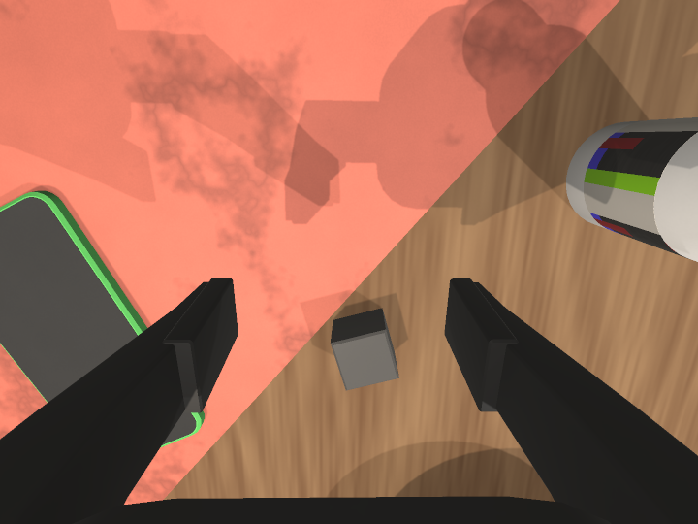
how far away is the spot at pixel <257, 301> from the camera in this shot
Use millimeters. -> 201 millimetres
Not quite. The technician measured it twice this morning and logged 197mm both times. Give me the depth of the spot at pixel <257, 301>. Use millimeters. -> 197 millimetres
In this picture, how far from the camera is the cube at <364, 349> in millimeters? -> 178 millimetres
